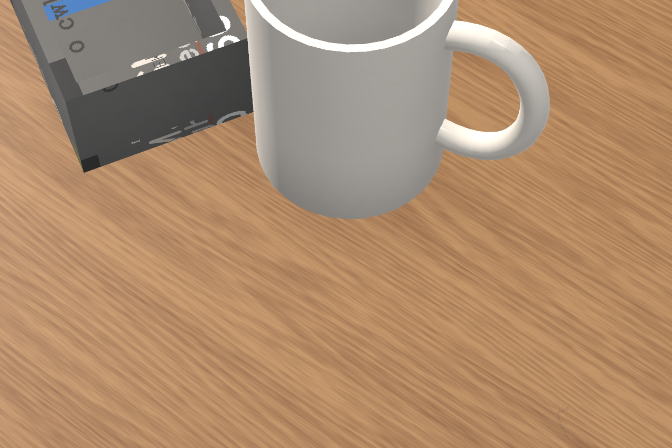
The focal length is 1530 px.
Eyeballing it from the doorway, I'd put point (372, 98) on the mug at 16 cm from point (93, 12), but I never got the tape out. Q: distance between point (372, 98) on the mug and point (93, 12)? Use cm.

15.9

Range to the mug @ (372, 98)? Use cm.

49.6

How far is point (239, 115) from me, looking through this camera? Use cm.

58.1

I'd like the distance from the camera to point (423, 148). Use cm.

53.8

